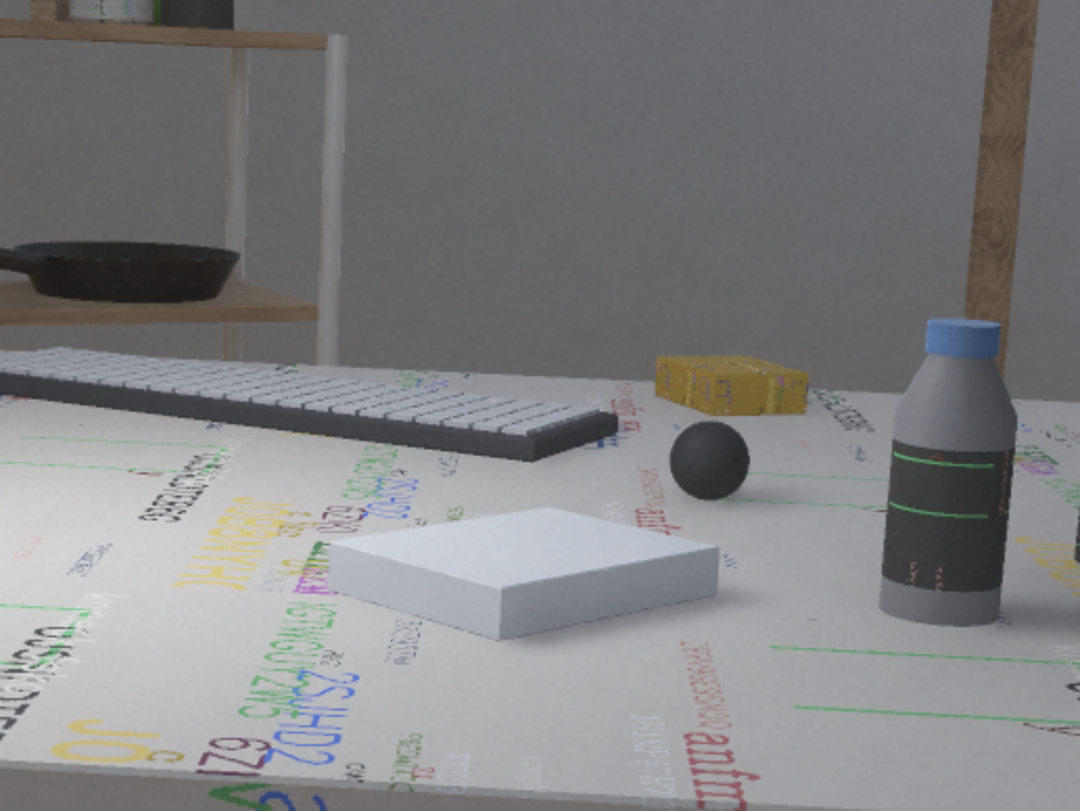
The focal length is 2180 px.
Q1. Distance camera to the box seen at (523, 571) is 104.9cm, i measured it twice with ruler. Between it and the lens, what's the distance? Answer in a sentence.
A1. You said it's 104.9cm.

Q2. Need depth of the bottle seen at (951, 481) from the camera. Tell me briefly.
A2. Depth: 107.2cm.

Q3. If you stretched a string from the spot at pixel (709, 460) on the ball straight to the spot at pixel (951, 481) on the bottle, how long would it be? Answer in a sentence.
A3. It comes to 29.9cm.

